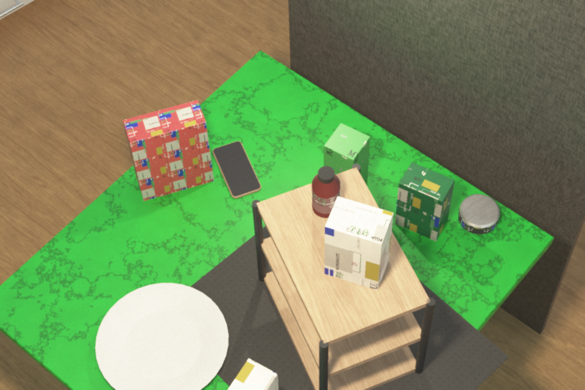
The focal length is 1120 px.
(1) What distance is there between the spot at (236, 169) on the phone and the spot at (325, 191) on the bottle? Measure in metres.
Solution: 0.51m
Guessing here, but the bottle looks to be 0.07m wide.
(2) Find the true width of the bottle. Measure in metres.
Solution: 0.05m
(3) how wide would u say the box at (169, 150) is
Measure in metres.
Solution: 0.16m
